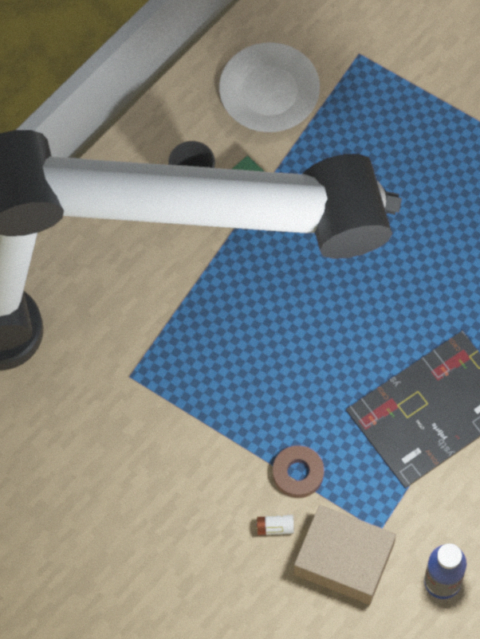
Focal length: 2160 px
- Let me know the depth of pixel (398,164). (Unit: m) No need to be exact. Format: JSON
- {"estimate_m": 3.2}
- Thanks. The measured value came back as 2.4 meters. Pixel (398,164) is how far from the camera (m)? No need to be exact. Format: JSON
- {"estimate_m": 2.4}
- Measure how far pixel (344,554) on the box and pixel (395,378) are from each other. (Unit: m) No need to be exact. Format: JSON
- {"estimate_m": 0.2}
